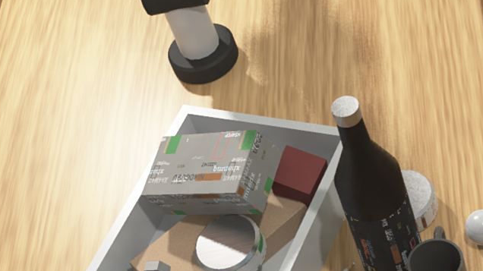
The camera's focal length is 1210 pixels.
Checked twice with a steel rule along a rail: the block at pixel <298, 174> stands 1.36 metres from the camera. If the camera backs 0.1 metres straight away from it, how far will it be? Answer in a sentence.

That would be 1.46 metres.

